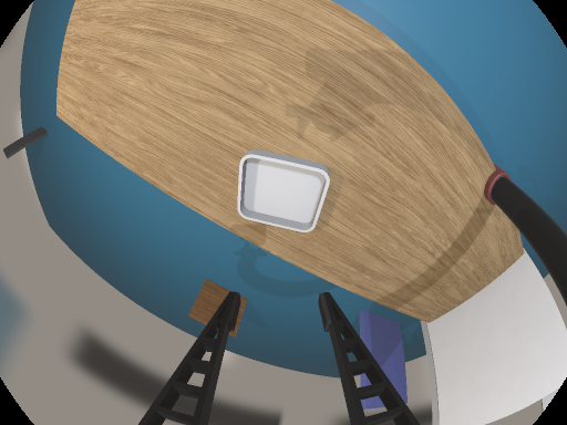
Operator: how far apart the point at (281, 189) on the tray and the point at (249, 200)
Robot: 8 centimeters
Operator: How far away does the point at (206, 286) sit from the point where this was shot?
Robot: 182.5 centimeters
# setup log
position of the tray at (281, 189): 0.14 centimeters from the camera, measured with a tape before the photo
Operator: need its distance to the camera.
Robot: About 41.8 centimeters, going by the photo. Is 0.14 centimeters a typo?
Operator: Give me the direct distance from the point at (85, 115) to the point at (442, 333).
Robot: 156.8 centimeters
